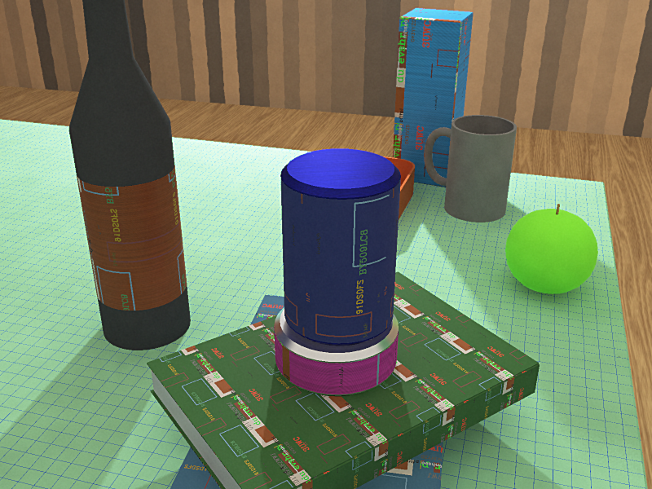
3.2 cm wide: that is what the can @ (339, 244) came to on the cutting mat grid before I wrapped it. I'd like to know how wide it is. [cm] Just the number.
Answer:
3.2
